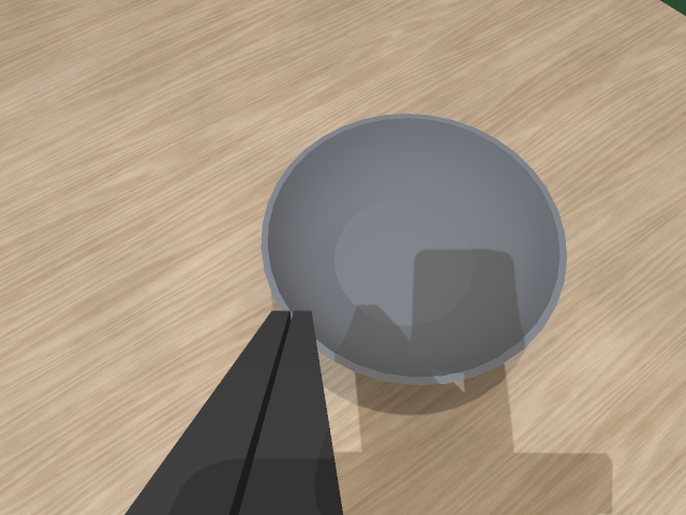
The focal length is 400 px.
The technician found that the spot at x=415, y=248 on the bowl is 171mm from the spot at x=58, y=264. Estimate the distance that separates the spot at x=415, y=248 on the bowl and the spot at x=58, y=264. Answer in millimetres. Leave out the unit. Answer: 171
